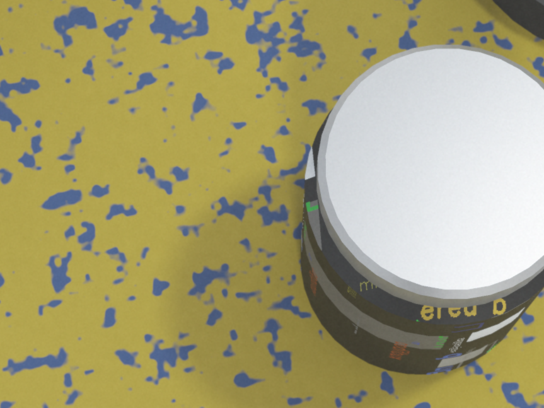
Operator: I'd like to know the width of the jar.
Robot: 7.4 cm
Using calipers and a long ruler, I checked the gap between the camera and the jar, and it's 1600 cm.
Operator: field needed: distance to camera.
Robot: 1600 cm can't be right. It looks like about 37.5 cm.
